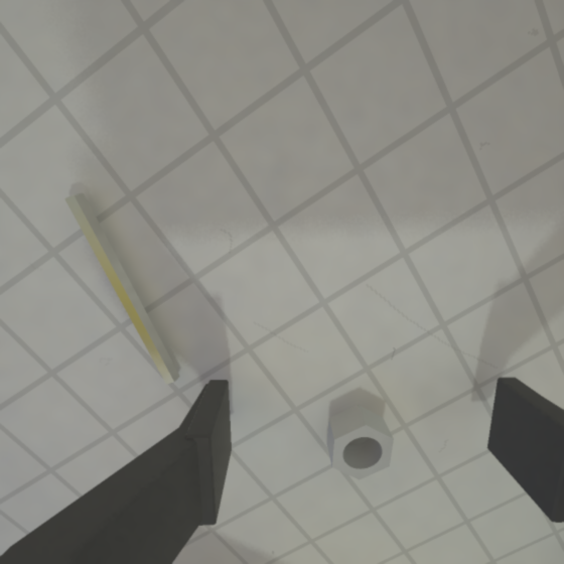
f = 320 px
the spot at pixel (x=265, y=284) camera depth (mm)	96
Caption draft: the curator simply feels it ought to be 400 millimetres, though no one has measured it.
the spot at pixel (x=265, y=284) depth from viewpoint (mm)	96
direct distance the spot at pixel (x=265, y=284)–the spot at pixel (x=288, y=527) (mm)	101
